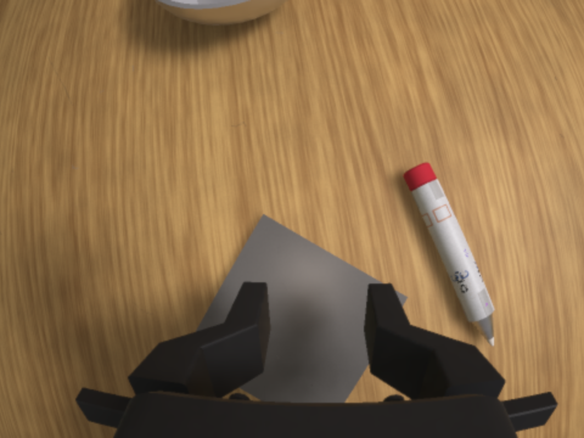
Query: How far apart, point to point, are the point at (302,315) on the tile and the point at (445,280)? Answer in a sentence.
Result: Taking depth into account, the point at (302,315) on the tile and the point at (445,280) are 0.073 meters apart.
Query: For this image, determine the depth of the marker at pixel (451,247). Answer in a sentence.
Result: Seen from the camera, the marker at pixel (451,247) lies at a depth of 0.155 meters.
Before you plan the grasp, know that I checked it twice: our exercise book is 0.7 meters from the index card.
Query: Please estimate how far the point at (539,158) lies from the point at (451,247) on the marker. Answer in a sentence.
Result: Taking depth into account, the point at (451,247) on the marker and the point at (539,158) are 0.085 meters apart.
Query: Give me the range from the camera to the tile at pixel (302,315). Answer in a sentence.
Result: Relative to the camera, the tile at pixel (302,315) sits at a depth of 0.165 meters.
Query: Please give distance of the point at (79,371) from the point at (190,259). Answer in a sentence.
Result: Going straight from the point at (79,371) to the point at (190,259) covers 0.099 meters.
